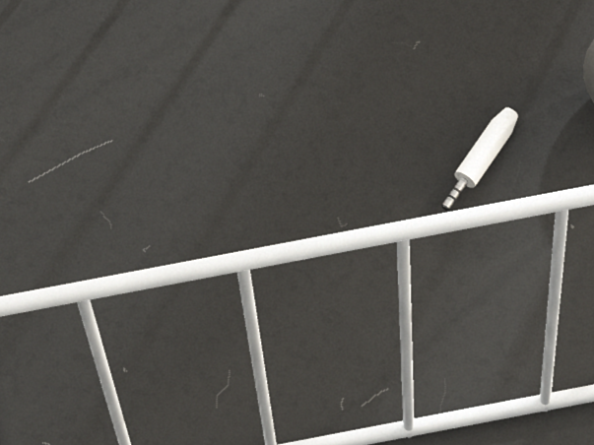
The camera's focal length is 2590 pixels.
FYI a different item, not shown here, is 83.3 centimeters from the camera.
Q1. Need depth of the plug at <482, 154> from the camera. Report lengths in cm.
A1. ~95.1 centimeters.

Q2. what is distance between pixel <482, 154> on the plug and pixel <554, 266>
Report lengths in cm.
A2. ~14.7 centimeters.

